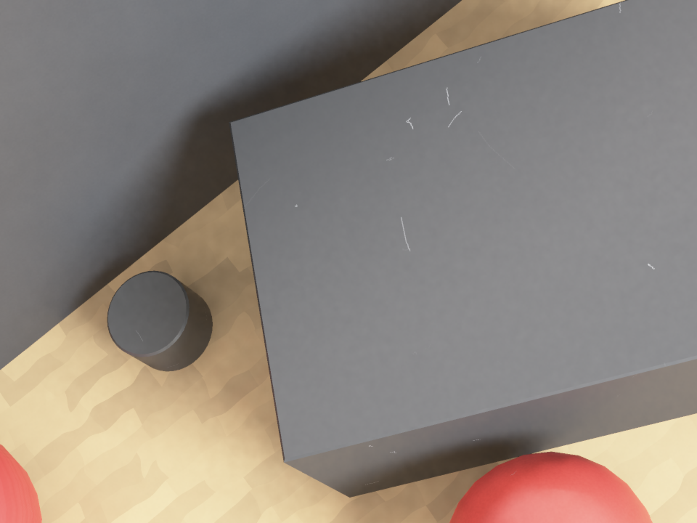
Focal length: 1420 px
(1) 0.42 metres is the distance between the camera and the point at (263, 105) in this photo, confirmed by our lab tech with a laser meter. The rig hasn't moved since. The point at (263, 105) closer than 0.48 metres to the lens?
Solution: Yep
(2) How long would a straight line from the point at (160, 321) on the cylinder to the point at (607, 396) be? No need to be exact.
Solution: 0.14 metres
